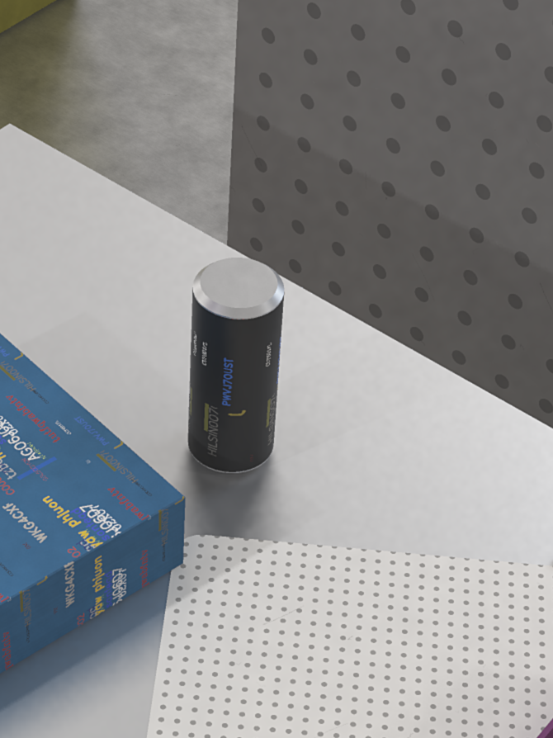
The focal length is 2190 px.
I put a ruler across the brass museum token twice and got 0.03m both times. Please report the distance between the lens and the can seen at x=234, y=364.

approx. 1.27m

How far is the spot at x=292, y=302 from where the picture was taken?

approx. 1.46m

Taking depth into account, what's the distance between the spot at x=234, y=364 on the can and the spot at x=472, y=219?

approx. 0.51m

